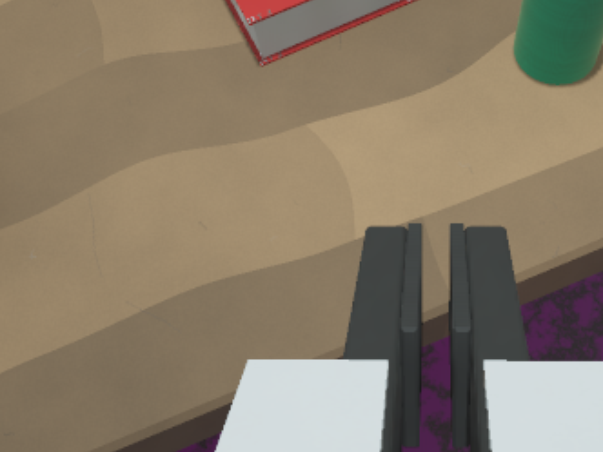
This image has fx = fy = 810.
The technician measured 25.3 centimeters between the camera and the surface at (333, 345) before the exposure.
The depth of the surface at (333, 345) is 25.3 centimeters.
